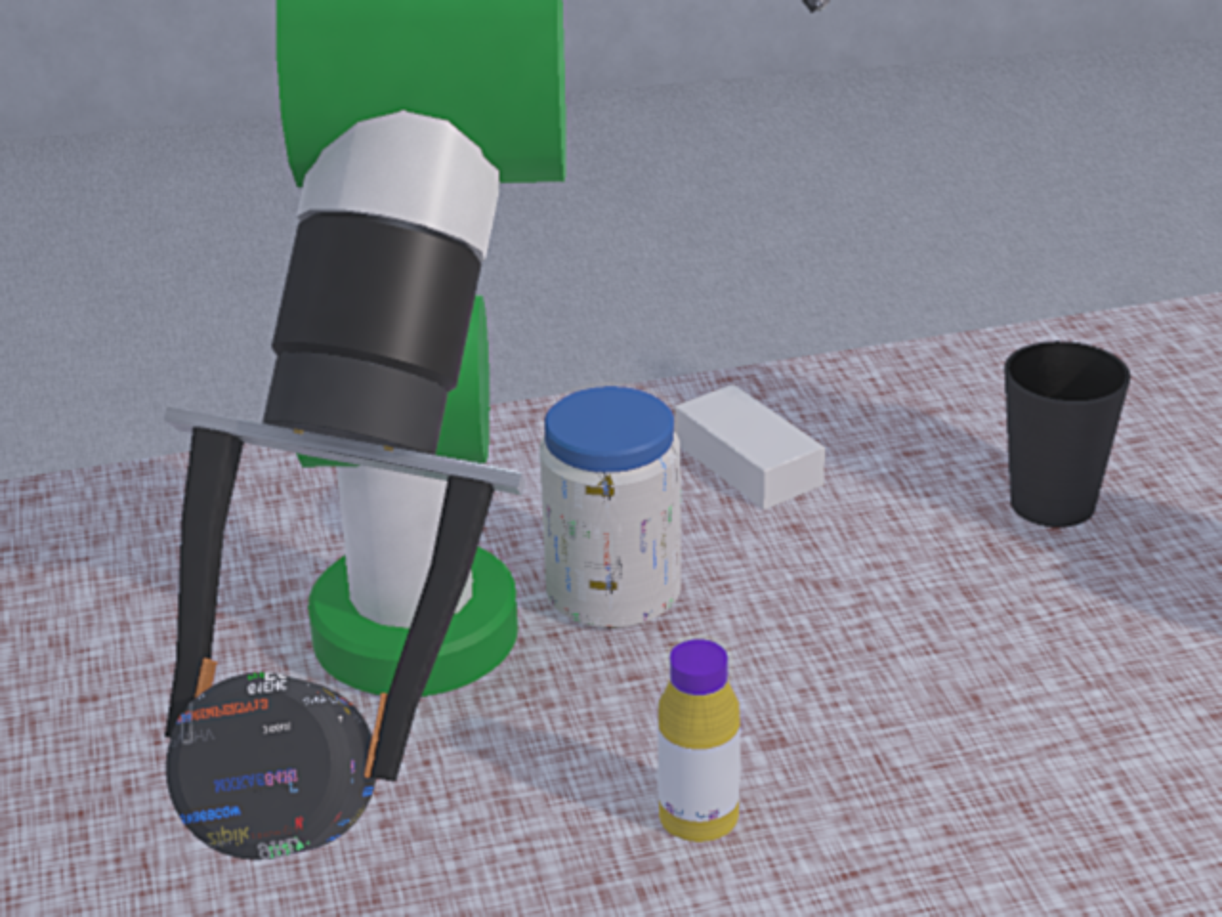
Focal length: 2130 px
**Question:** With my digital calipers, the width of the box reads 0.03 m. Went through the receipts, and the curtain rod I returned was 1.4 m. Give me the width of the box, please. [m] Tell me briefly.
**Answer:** 0.03 m wide.

